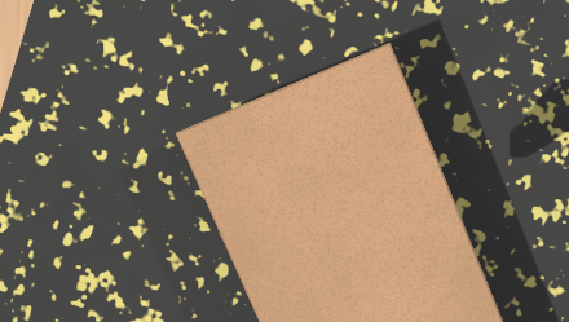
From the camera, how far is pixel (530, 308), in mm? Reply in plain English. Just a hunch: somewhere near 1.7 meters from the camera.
Estimated at 407mm.
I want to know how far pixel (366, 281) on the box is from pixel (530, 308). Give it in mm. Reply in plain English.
Around 113mm, point to point.
